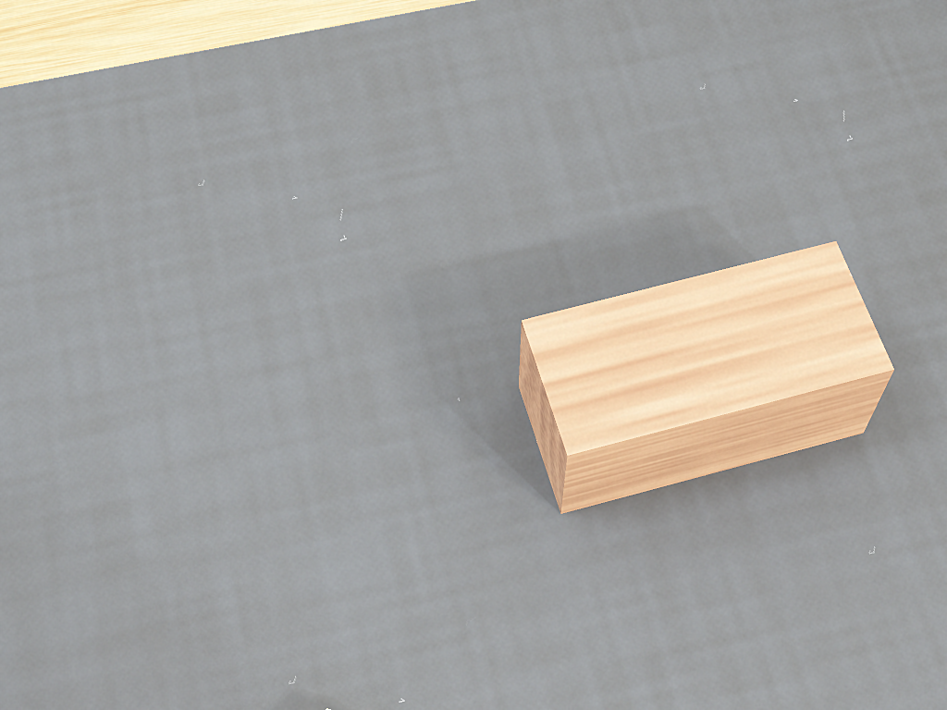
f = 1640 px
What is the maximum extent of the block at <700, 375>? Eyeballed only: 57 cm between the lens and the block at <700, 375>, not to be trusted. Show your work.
Depth ≈ 42.6 cm
Edges: (530, 420), (875, 327)
Size in the image = √((875 - 530)² + (420 - 327)²) = 357 px
Actual size = depth · size in the image / focal length = 42.6 · 357 / 1640 = 9.3 cm
